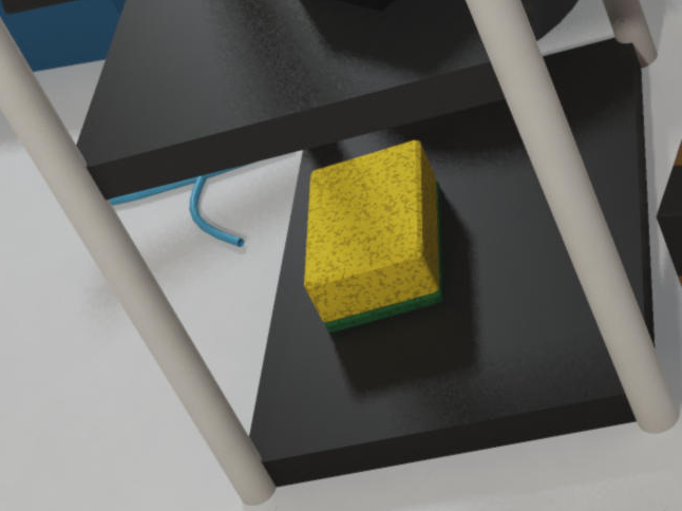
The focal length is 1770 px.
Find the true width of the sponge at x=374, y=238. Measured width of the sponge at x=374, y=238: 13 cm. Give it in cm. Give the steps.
Actual size ≈ 13.0 cm (your figure)
So the width is 13.0 cm.
